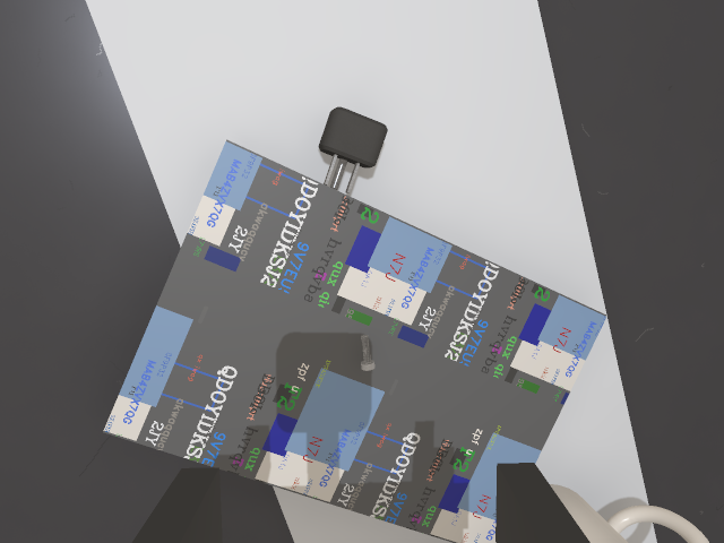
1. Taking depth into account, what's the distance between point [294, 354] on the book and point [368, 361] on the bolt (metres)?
0.041 m
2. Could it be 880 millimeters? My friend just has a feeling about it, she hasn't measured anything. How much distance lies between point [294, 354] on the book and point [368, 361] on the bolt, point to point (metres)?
0.041 m
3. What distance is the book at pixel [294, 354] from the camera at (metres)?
0.302 m
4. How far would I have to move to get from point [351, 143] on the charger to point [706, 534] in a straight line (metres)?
0.389 m
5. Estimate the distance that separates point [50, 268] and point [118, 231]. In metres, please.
0.041 m
